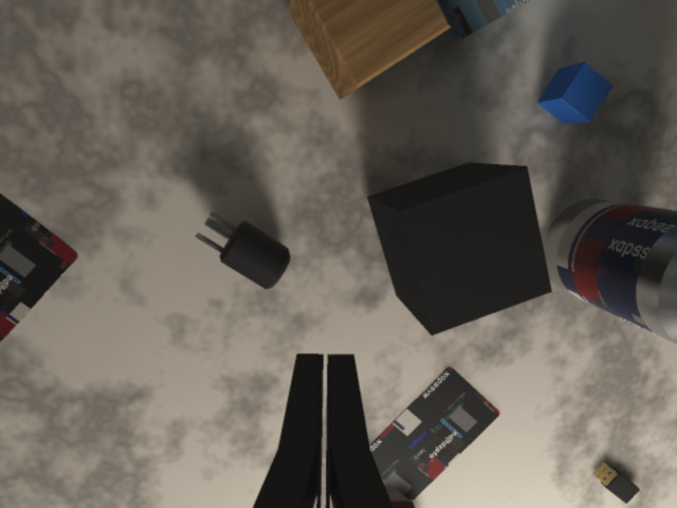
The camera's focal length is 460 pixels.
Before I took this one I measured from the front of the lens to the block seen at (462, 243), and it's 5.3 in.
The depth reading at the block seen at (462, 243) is 5.3 in.
